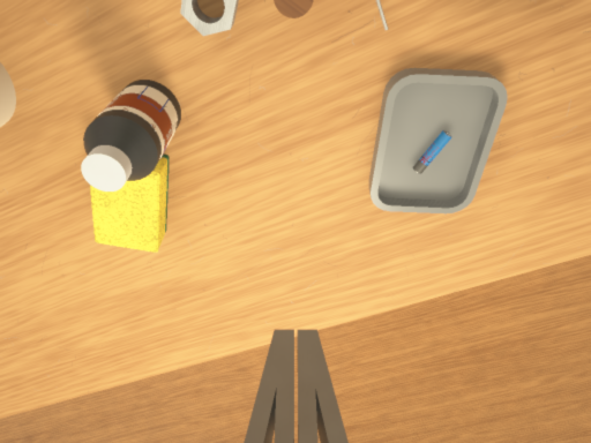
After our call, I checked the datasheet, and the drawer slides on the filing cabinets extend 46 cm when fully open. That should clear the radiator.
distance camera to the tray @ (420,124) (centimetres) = 39
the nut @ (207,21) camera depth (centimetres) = 33
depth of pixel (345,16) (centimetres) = 34
